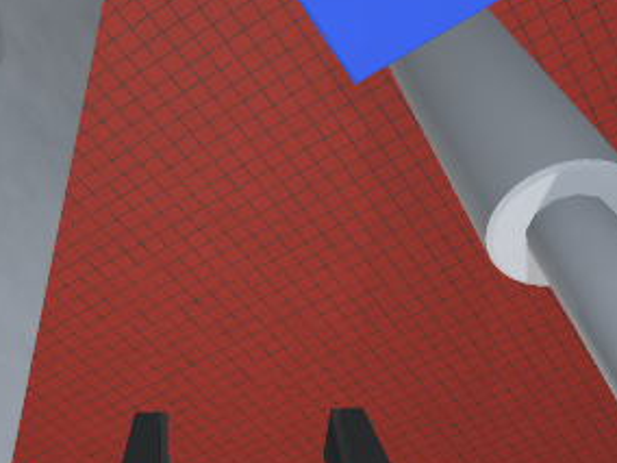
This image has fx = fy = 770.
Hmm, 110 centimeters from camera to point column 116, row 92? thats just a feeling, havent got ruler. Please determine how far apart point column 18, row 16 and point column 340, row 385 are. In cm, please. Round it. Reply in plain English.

Somewhere around 110 centimeters.

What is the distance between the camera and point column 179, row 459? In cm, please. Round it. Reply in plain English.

The depth is 164 centimeters.

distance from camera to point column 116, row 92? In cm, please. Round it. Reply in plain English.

It's roughly 109 centimeters from the lens.

